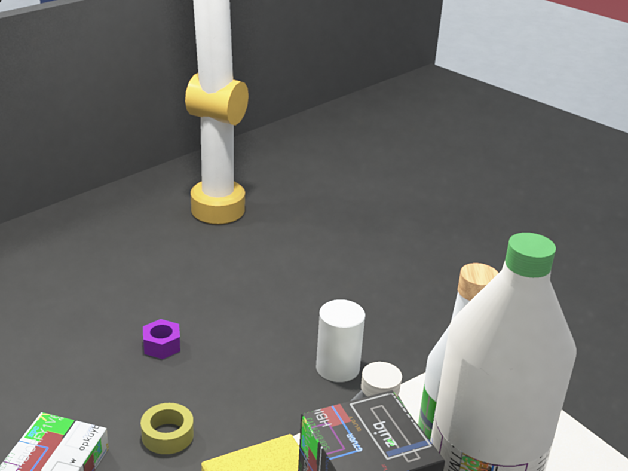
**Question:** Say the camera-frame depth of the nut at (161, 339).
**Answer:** 932 mm.

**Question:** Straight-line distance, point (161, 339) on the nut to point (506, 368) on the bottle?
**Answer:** 455 mm.

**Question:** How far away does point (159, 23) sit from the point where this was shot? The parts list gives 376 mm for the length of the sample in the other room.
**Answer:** 1209 mm.

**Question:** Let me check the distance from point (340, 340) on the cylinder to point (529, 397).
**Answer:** 323 mm.

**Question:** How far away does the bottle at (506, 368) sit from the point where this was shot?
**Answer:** 580 mm.

